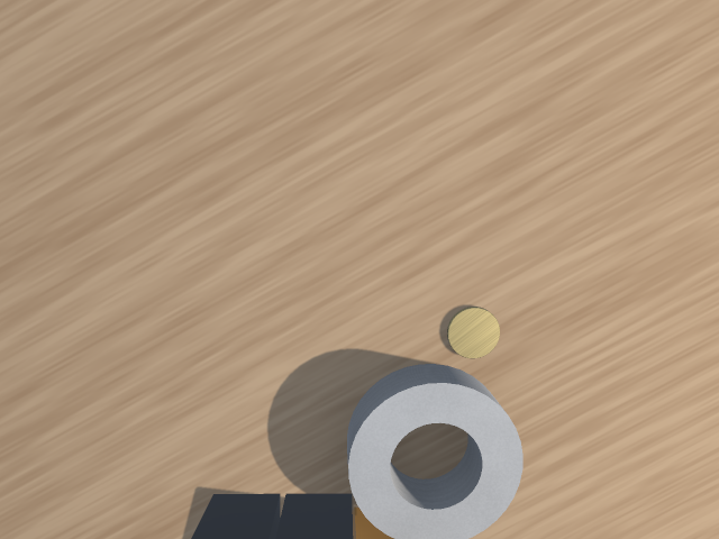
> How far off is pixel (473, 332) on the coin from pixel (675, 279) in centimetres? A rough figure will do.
I get 8cm.
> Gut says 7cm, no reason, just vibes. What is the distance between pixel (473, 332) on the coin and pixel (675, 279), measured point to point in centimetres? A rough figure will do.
About 8cm, straight-line.
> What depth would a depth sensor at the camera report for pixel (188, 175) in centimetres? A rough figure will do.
Close to 18cm.
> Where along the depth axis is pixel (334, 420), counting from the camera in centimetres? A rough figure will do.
Roughly 19cm.
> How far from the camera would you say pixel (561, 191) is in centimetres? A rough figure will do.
Approximately 18cm.
